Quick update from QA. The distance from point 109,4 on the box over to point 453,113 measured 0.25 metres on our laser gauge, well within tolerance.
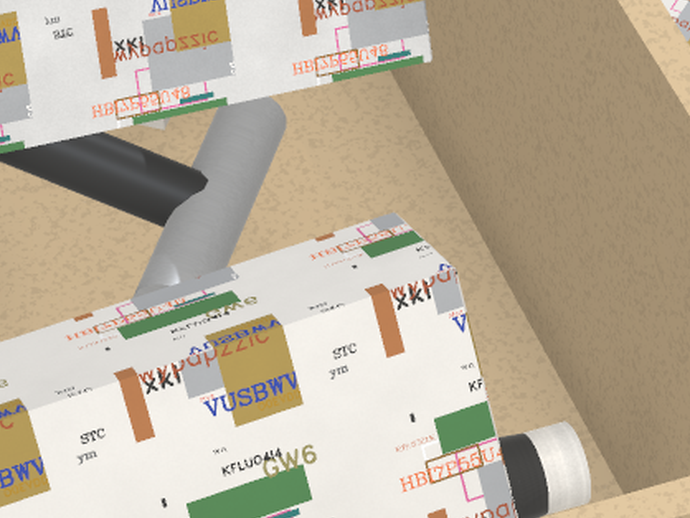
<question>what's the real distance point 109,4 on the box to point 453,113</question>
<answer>0.25 metres, as you mentioned.</answer>
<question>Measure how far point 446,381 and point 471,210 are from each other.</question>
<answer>I get 0.31 metres.</answer>
